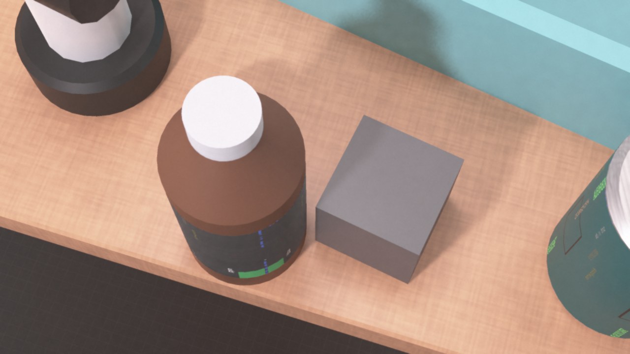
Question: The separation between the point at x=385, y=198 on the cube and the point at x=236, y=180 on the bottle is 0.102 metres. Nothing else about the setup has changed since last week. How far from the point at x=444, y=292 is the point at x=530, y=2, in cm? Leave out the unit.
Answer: 19.6

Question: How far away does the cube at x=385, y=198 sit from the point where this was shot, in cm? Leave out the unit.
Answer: 47.5

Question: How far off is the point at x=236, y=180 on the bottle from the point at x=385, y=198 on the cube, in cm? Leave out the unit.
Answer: 10.2

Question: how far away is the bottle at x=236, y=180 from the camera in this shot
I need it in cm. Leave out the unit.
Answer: 40.2

